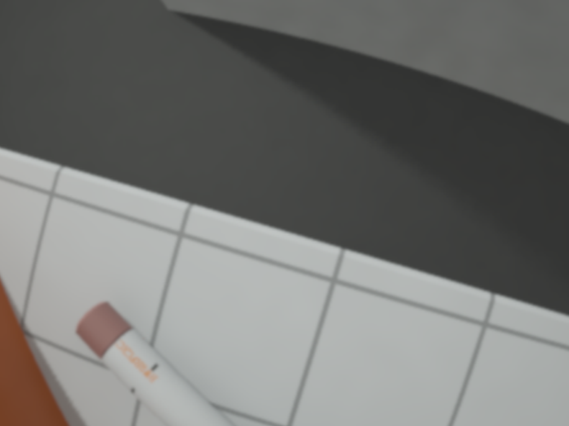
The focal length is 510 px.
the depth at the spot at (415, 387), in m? 0.146
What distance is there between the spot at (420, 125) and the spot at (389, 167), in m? 0.096
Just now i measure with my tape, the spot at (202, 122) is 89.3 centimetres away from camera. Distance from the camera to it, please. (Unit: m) 0.893
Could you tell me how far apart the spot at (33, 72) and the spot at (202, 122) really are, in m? 0.396
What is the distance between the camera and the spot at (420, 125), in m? 0.857
